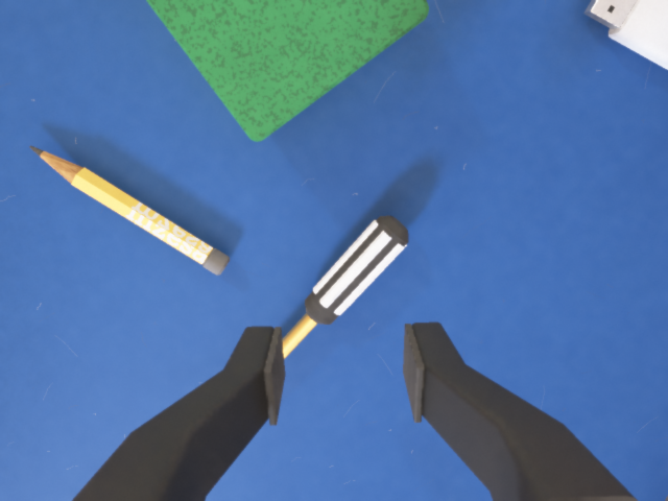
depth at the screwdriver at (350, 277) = 167mm
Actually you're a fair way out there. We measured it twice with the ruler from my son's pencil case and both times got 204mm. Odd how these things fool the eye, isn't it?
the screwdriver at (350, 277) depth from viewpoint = 204mm
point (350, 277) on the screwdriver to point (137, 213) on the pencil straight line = 107mm
